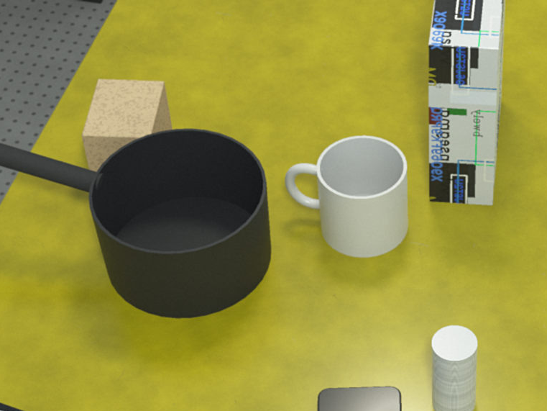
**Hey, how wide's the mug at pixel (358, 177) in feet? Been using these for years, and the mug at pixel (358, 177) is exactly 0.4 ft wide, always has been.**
0.4 ft

